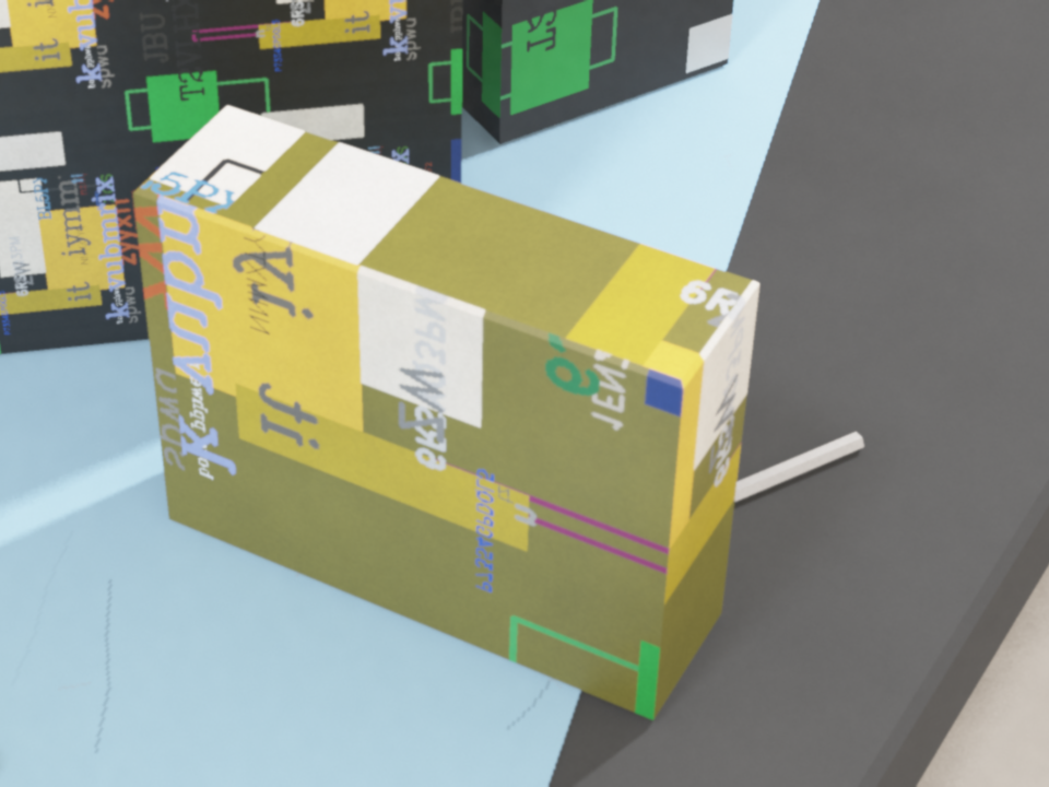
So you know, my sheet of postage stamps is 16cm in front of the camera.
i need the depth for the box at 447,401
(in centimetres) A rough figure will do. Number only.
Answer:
35
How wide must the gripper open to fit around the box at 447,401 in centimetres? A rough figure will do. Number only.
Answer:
10
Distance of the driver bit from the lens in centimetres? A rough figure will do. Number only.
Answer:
41
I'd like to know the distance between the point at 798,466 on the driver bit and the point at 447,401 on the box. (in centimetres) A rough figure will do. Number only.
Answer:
9
